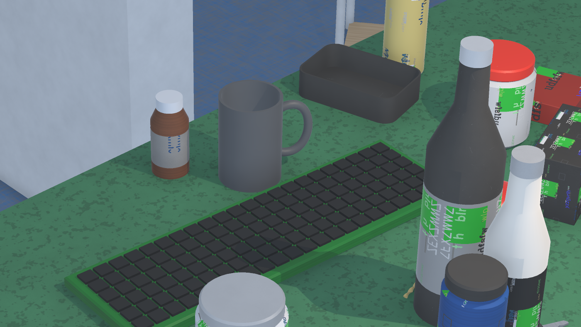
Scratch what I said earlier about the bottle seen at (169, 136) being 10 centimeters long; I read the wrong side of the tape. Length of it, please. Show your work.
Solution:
Distance from the camera ~ 177.5 cm
Endpoints: (169, 89), (170, 179)
Size in the image = sqrt((170 - 169)**2 + (179 - 89)**2) = 90 px
Focal length ~ 1590 px
Physical size = distance from the camera * size in the image / focal length = 177.5 * 90 / 1590 = 10.0 cm
